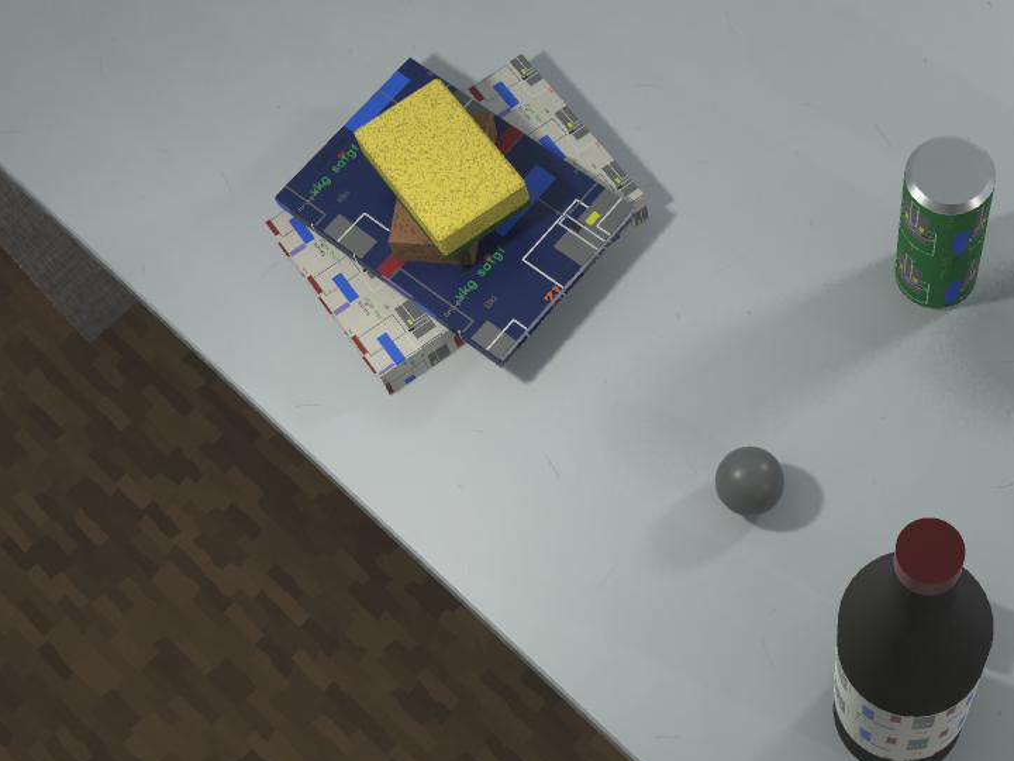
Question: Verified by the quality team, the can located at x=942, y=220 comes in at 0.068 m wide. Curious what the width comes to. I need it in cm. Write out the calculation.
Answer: Actual size = 6.8 cm (given)
No estimate is needed, so the answer is 6.8 cm.
